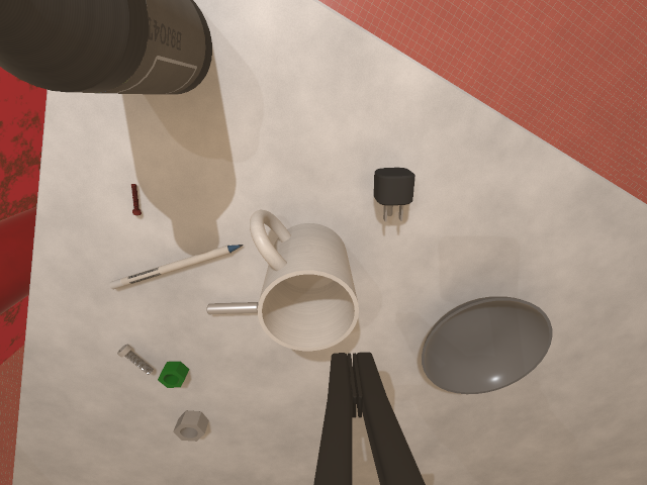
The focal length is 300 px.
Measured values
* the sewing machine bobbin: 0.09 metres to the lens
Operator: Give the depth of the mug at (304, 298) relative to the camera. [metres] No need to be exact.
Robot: Its depth is about 0.27 metres.
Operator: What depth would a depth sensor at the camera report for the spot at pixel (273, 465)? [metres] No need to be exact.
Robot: The spot at pixel (273, 465) sits about 0.42 metres away.
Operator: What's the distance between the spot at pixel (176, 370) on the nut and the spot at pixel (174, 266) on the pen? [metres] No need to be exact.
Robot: I'd say 0.13 metres.
